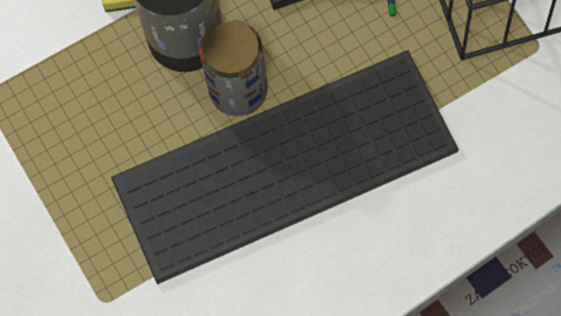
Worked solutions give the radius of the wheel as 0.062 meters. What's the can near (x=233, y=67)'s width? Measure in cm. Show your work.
Depth ≈ 162.7 cm
Edge pixels: (204, 75), (263, 61)
Size in pixels = √((263 - 204)² + (75 - 61)²) = 61 px
Focal length ≈ 1560 px
Physical size = depth · size in pixels / focal length = 162.7 · 61 / 1560 = 6.4 cm
